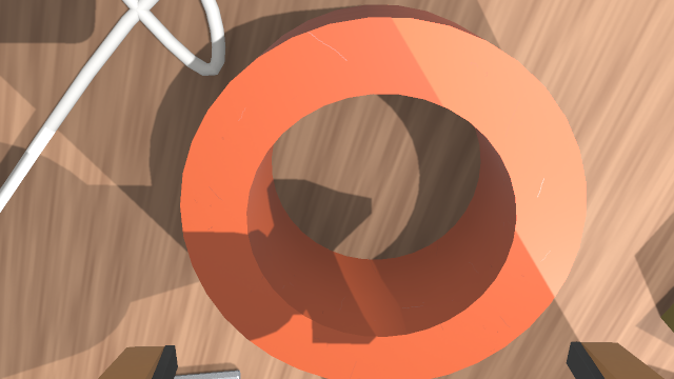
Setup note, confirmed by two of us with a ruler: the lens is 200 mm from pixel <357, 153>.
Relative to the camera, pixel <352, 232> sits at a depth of 212 mm.
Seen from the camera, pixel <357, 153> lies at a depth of 200 mm.
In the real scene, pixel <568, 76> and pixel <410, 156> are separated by 60 mm, point to point.
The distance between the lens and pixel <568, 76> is 187 mm.
